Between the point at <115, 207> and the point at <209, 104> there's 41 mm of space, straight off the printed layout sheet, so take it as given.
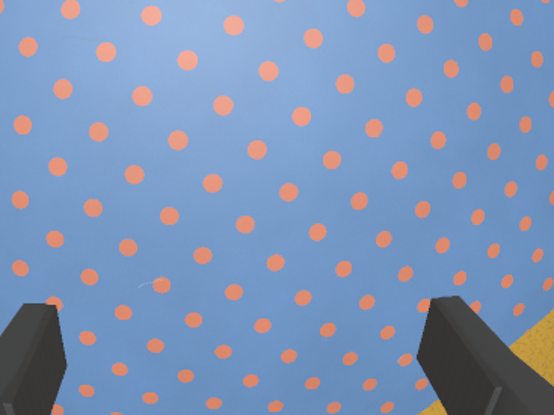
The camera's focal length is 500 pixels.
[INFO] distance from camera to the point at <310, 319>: 164 mm.
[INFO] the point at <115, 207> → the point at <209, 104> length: 41 mm.
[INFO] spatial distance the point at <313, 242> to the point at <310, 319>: 28 mm.
